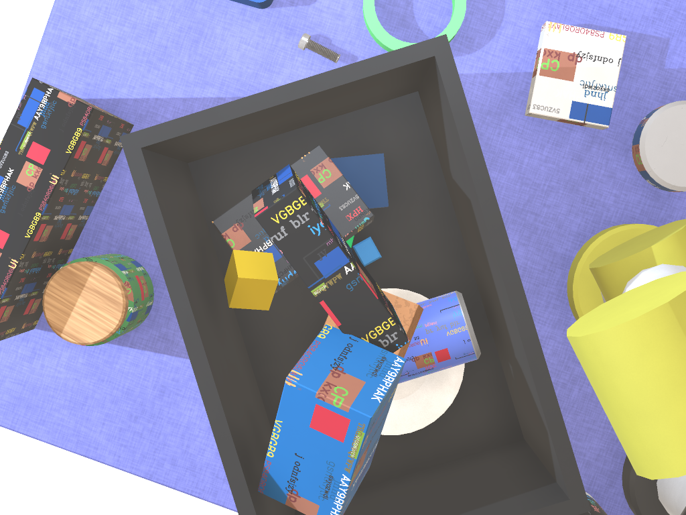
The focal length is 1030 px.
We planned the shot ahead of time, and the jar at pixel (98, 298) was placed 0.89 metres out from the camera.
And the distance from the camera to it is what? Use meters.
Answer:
0.89 metres
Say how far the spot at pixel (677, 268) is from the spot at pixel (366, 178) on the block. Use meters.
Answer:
roughly 0.287 metres
